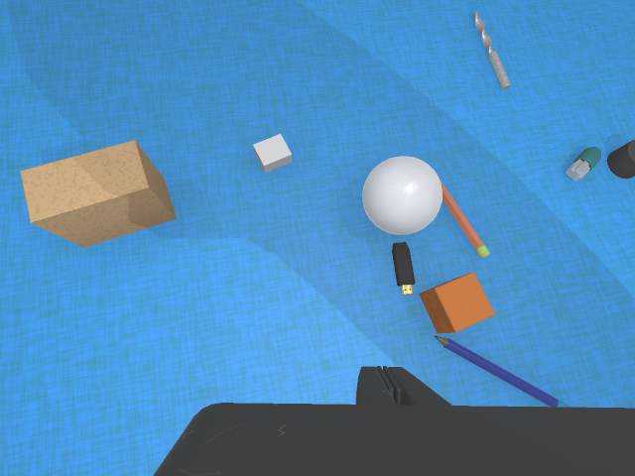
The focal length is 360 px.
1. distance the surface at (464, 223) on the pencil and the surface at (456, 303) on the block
~0.074 m
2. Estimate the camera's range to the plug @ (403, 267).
~0.272 m
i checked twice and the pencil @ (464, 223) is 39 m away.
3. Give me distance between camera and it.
39 m can't be right. It looks like about 0.285 m.
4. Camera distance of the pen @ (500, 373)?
~0.257 m
